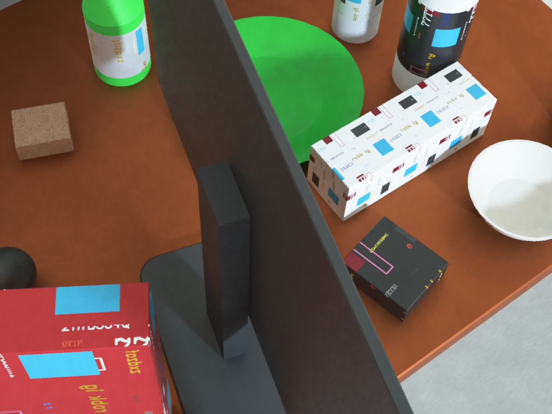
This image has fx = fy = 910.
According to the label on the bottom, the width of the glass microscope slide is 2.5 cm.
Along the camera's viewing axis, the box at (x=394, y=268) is 95.4 cm out.
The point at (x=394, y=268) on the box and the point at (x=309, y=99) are 25.4 cm apart.
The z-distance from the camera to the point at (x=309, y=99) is 109.6 cm.
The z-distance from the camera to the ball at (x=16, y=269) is 91.2 cm.
